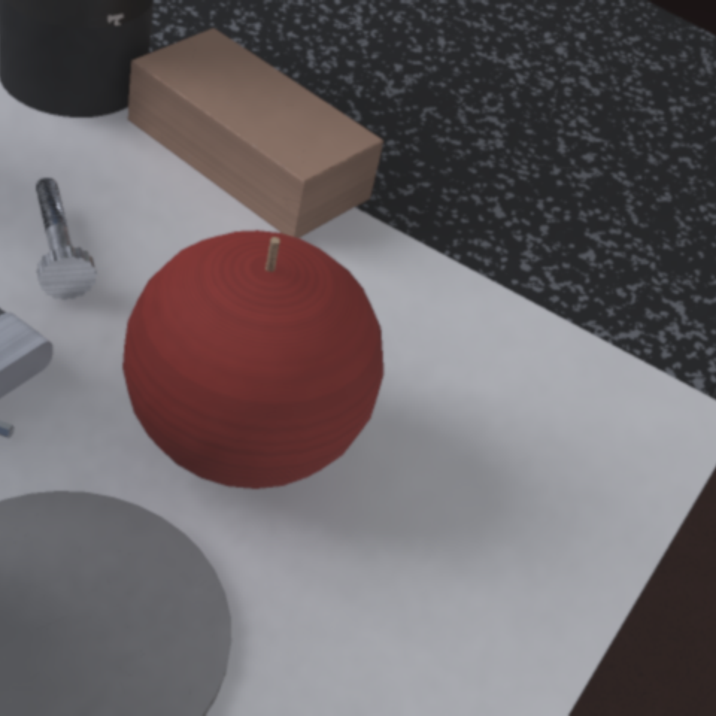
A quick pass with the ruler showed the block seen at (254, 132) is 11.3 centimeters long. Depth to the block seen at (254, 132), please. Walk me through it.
Real size ≈ 11.3 cm (as stated)
Edges: (139, 58), (358, 204)
Size in the image = √((358 - 139)² + (204 - 58)²) = 263 px
Focal length ≈ 1300 px
Distance = focal length · real size / size in the image = 1300 · 11.3 / 263 = 55.9 cm
